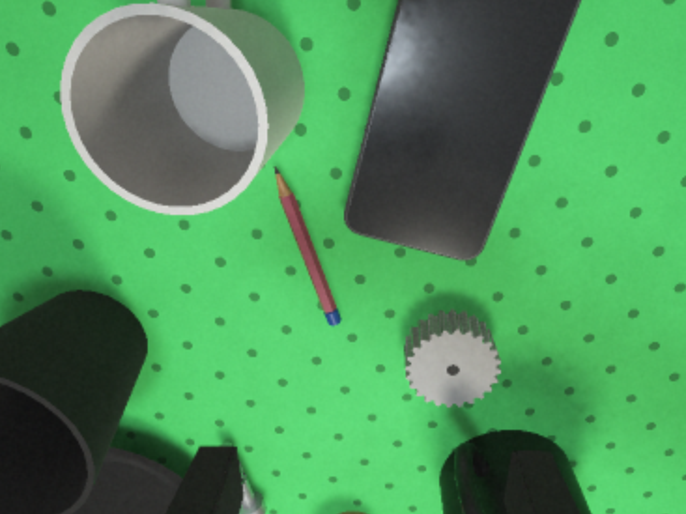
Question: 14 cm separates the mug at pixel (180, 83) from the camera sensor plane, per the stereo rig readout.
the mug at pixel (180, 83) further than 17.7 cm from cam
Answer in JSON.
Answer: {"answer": false}

